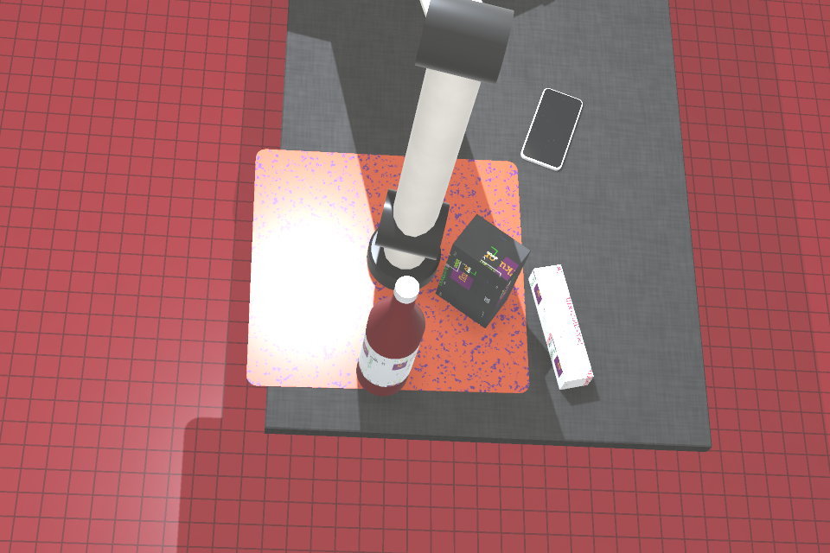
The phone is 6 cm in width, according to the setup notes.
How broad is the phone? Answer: 6 cm
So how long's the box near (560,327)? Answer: Approximately 17 cm
